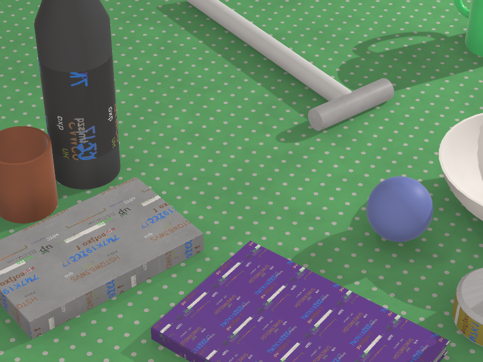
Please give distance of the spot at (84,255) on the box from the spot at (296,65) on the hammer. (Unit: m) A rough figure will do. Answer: 0.42 m
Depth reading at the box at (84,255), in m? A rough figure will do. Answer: 1.09 m
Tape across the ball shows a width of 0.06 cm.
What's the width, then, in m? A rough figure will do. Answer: I think there's been a mix-up: it looks like 0.06 m, not 0.06 cm.
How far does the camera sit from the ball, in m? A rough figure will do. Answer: 1.09 m
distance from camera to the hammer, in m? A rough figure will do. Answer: 1.35 m
